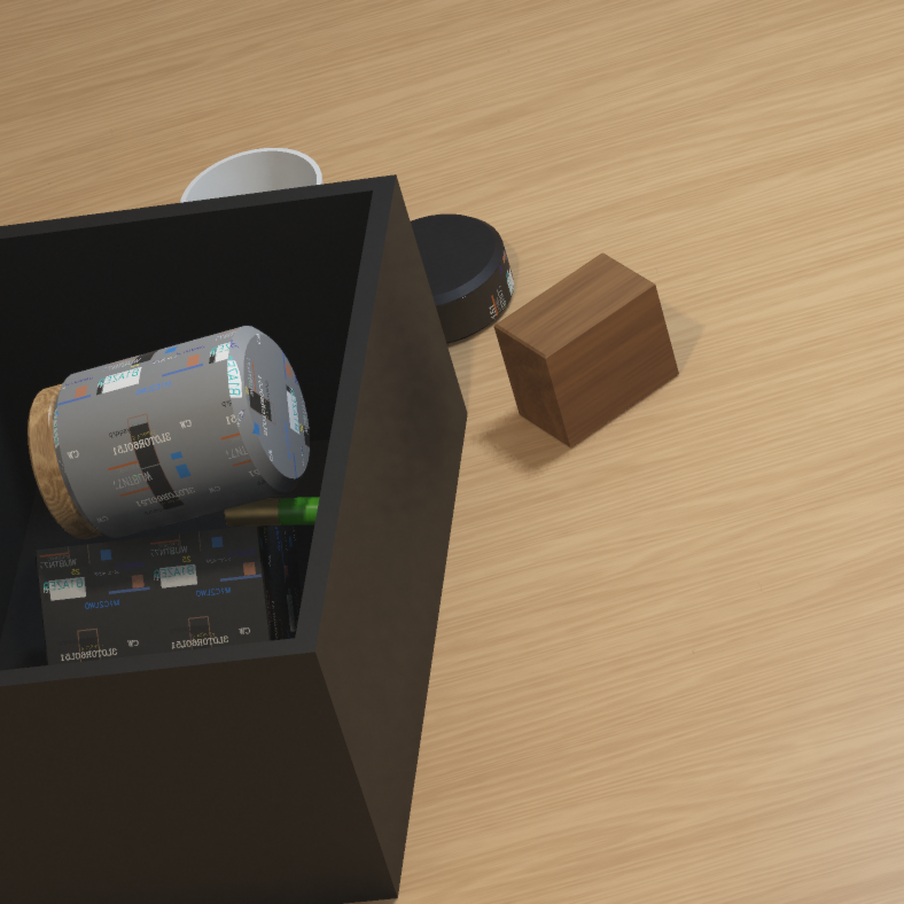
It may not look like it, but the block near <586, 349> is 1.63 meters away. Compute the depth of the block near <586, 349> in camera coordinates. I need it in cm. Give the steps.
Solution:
Depth = 163.0 cm (as stated)
So the depth is 163.0 cm.
